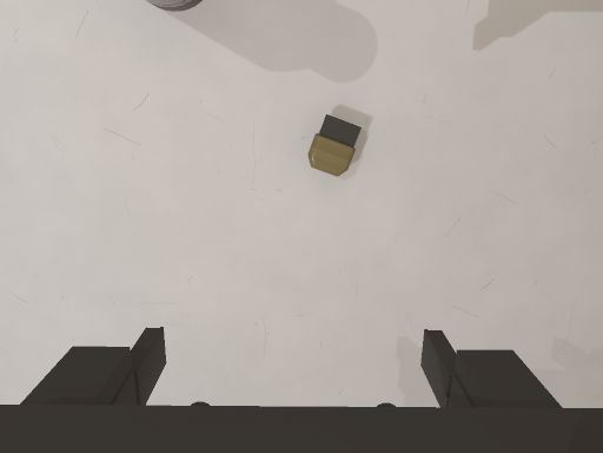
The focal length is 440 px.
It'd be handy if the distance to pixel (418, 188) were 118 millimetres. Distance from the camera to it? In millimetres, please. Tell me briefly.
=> Relative to the camera, pixel (418, 188) sits at a depth of 298 millimetres.
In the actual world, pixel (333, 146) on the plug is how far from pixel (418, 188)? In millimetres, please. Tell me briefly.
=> The direct distance between pixel (333, 146) on the plug and pixel (418, 188) works out to 68 millimetres.
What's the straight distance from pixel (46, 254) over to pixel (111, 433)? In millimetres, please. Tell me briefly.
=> Taking depth into account, pixel (46, 254) and pixel (111, 433) are 274 millimetres apart.
